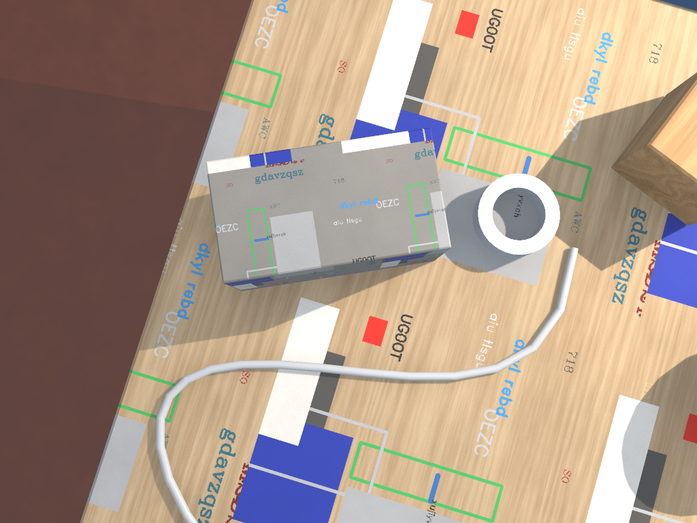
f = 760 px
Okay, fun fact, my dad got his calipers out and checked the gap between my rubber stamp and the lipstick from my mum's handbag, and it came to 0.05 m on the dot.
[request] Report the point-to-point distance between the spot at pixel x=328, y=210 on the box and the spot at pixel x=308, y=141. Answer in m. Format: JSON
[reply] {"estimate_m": 0.1}
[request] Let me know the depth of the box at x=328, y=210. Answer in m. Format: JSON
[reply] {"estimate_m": 0.4}
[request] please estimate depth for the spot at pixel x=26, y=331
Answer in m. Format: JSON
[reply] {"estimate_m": 1.39}
